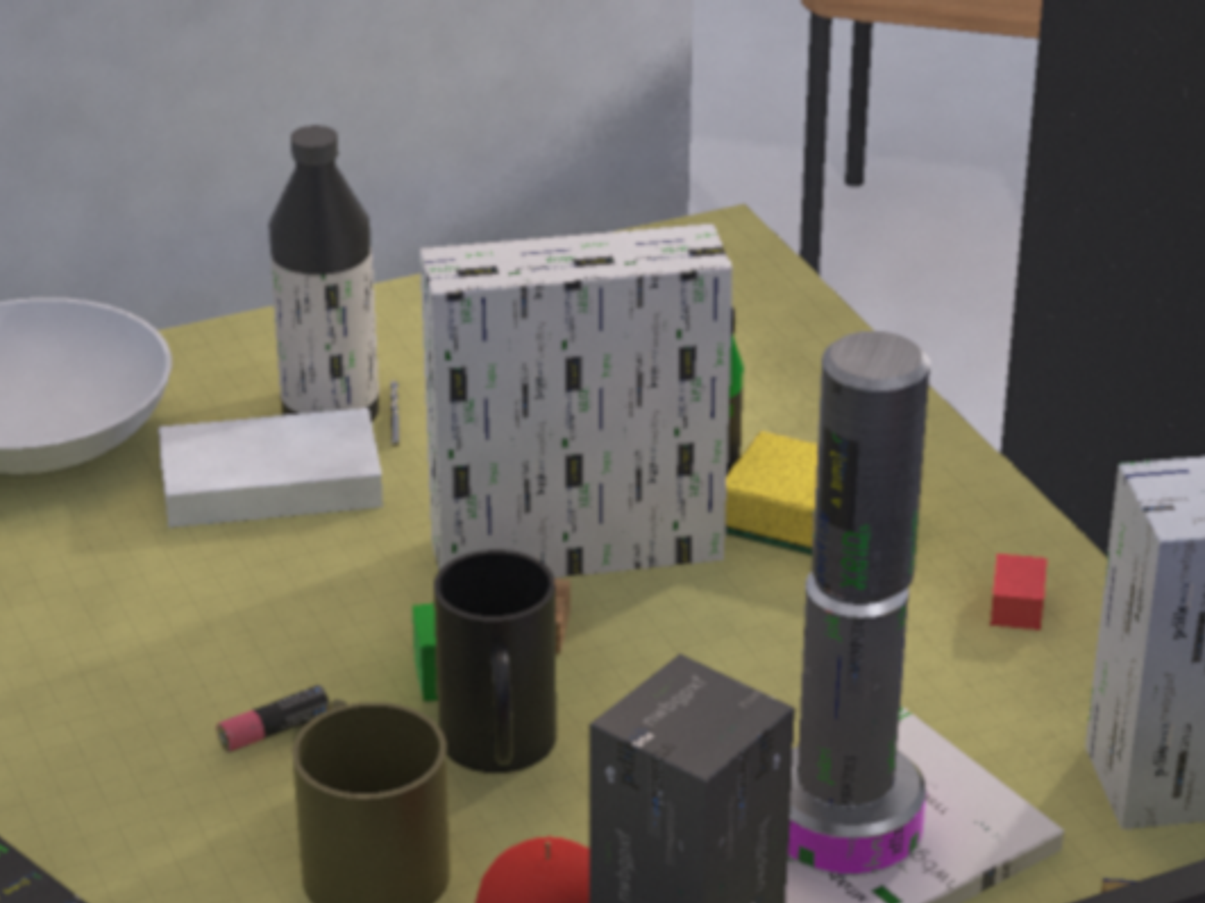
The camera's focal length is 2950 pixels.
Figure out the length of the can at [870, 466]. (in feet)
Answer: 0.5 ft
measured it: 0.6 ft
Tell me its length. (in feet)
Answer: 0.6 ft
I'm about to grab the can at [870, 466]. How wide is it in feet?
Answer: 0.2 ft
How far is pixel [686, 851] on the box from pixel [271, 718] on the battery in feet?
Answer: 1.7 ft
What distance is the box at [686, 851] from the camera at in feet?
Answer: 5.9 ft
